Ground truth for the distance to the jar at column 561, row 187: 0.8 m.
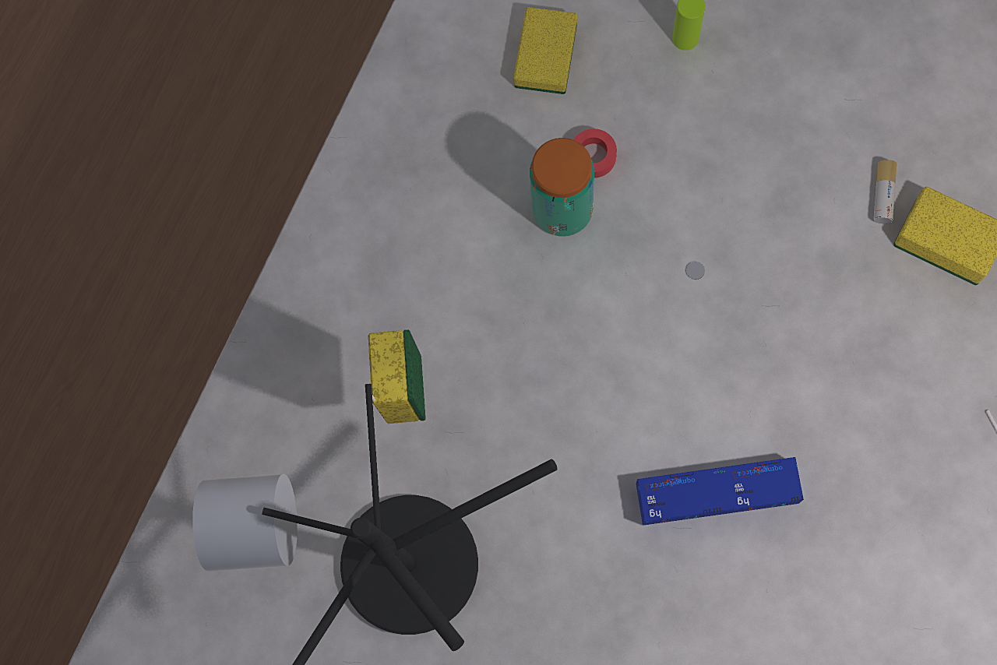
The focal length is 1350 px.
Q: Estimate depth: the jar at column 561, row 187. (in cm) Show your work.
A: Depth: about 80.0 cm (as stated)
So the depth is 80.0 cm.
